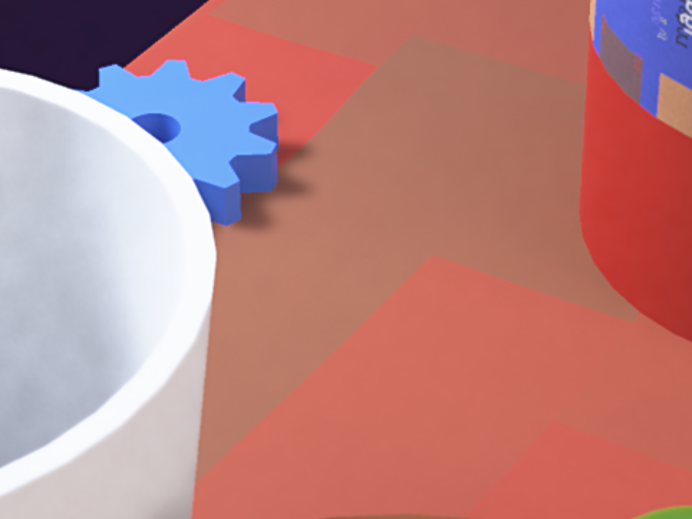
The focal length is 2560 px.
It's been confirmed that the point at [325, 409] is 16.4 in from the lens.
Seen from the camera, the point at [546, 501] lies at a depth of 15.7 in.
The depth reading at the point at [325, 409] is 16.4 in.
